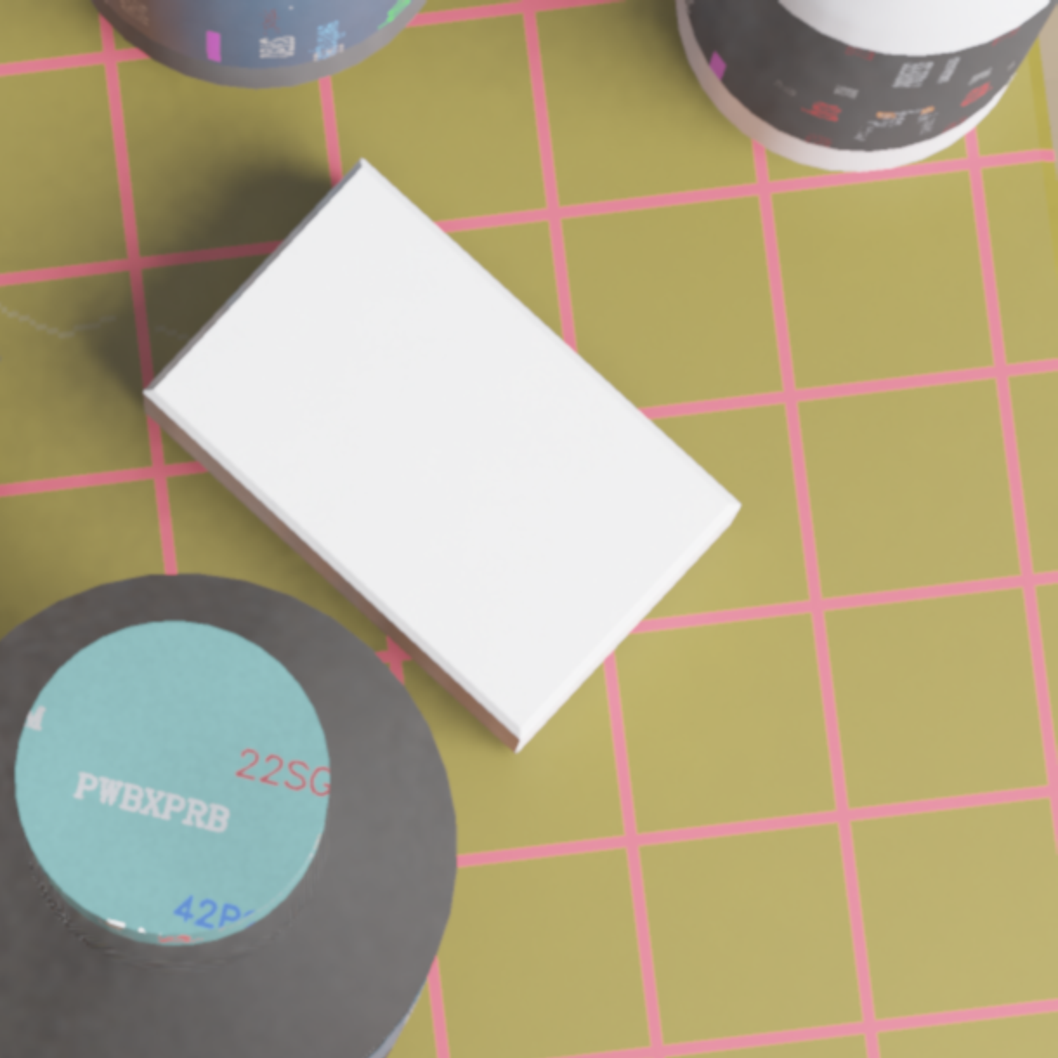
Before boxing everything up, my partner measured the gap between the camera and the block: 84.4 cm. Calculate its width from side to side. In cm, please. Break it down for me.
Depth ≈ 84.4 cm (as stated)
Opposite edges: (324, 578), (550, 333)
Span in pixels = √((550 − 324)² + (578 − 333)²) = 333 px
Focal length ≈ 7350 px
Physical span = depth × span in pixels ÷ focal length = 84.4 × 333 ÷ 7350 = 3.8 cm
